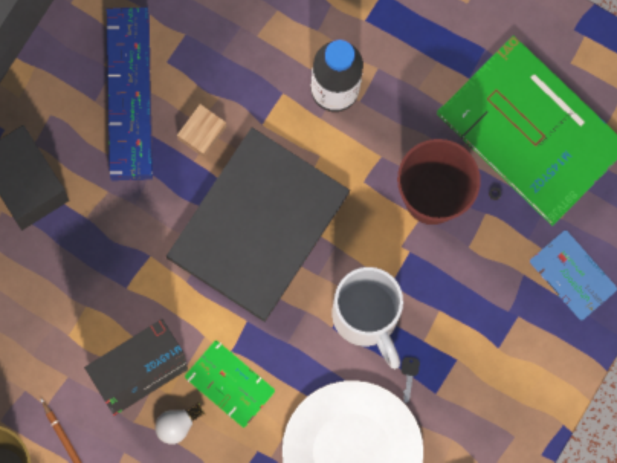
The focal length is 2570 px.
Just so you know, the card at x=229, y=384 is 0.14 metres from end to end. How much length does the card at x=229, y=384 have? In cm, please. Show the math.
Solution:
Real size = 14.0 cm (from the question)
Answer: 14.0 cm
